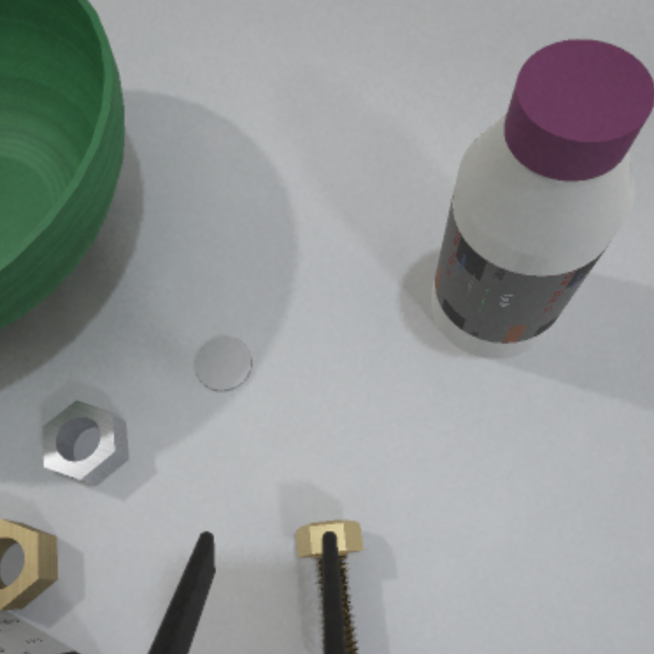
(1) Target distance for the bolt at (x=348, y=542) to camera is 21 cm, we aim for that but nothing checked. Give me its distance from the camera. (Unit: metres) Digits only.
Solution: 0.181
